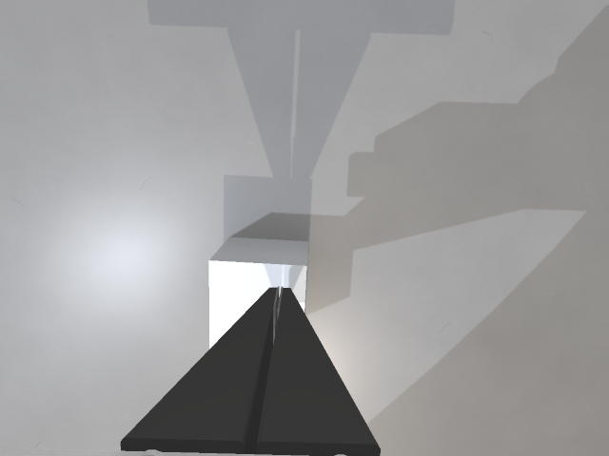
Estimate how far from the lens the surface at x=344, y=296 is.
Approx. 22.2 cm
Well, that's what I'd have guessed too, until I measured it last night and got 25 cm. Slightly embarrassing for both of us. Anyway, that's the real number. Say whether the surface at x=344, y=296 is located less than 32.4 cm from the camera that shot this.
Yes
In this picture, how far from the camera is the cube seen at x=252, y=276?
Approx. 20.1 cm
